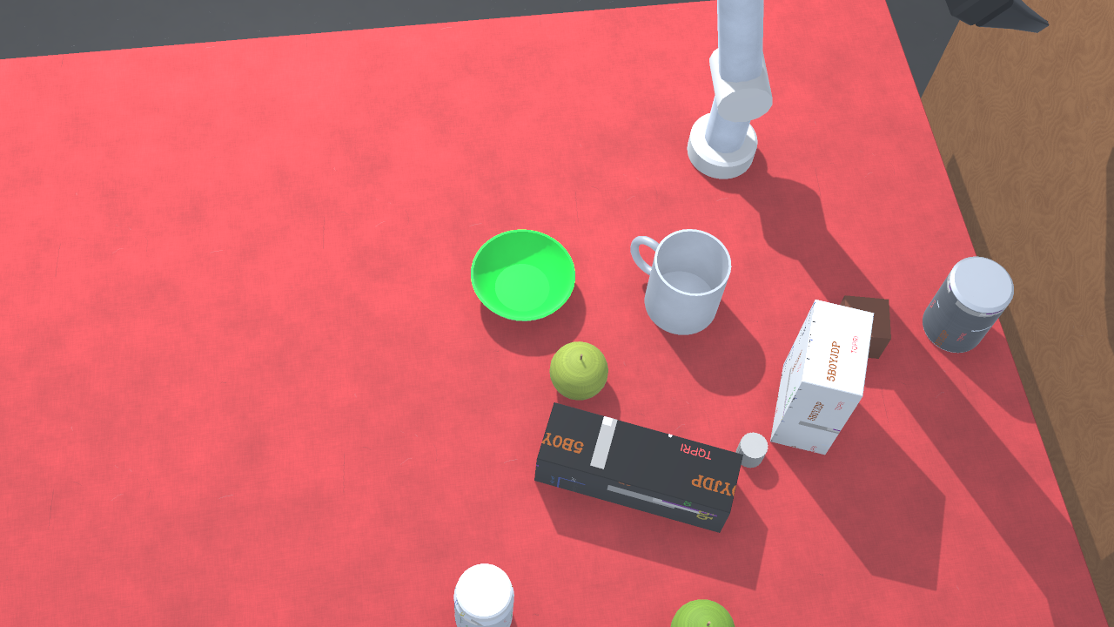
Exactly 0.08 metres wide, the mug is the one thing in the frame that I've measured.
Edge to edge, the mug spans 0.08 metres.
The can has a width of 0.06 metres.
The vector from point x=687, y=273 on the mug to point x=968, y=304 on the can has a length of 0.26 metres.
